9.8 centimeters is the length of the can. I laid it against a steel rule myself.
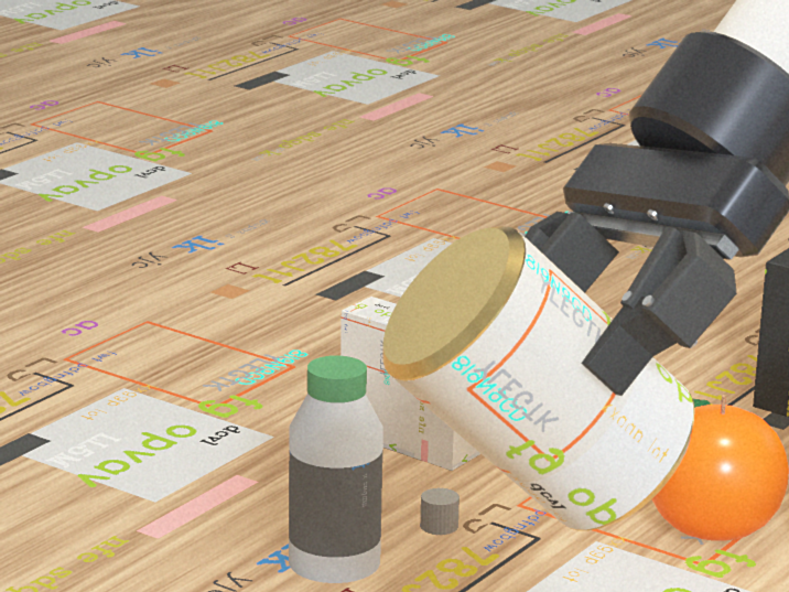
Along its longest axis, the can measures 9.8 centimeters.
